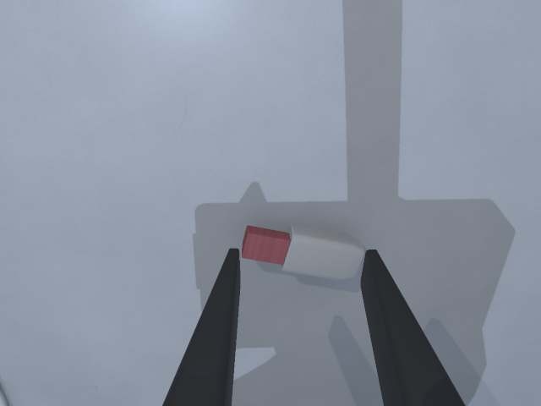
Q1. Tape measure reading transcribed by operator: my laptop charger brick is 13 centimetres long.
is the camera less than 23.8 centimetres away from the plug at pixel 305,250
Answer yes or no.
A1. Yes

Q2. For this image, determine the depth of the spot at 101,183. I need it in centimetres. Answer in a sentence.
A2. I'd estimate 18.6 centimetres.

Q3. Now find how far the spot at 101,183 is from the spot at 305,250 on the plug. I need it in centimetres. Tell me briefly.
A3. ~8.6 centimetres

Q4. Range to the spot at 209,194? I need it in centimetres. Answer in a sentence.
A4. It's 19.1 centimetres away.

